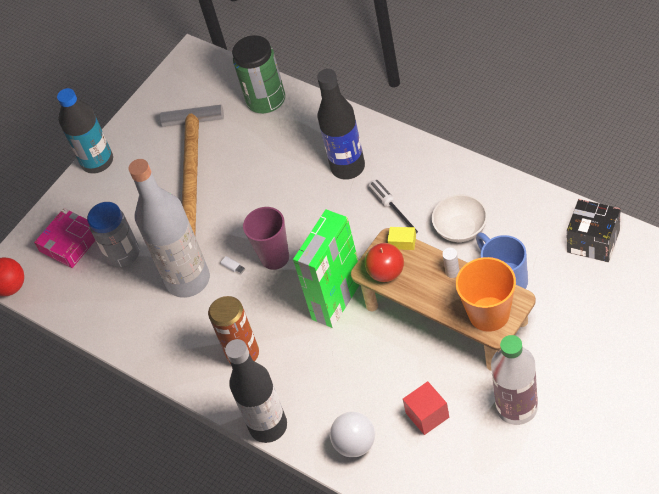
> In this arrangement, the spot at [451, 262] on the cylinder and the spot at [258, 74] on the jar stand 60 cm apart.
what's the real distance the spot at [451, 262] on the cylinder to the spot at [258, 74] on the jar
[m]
0.6 metres
